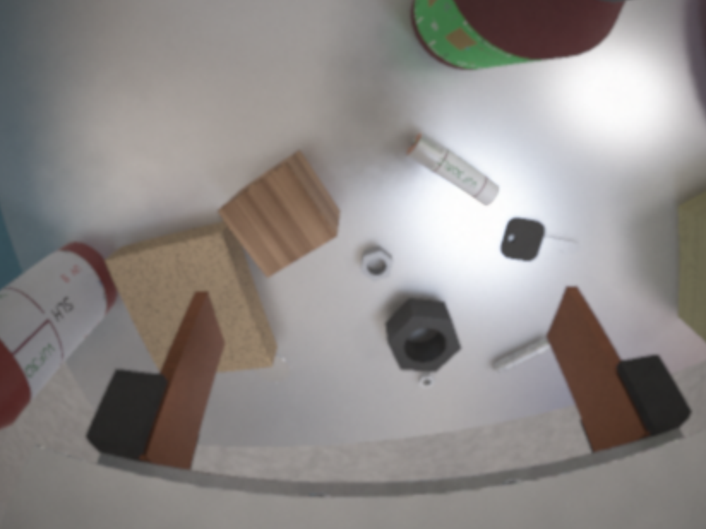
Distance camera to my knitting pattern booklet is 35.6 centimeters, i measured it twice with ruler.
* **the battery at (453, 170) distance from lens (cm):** 17.8
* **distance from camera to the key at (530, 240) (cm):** 20.6
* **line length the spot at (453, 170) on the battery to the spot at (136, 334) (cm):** 23
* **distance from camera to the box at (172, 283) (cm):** 19.8
